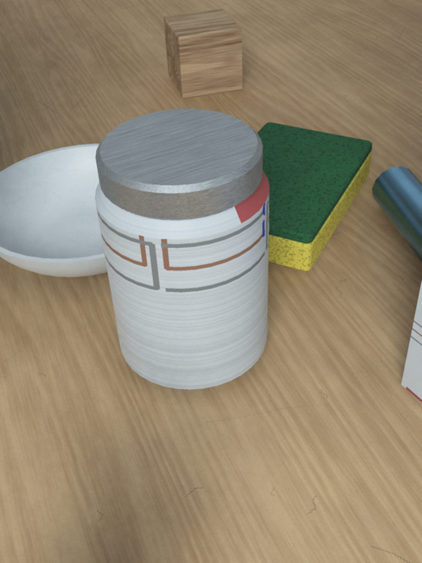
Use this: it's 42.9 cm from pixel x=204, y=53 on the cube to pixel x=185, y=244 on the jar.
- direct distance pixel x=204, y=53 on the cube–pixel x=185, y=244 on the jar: 42.9 cm.
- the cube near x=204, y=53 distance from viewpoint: 71.8 cm.
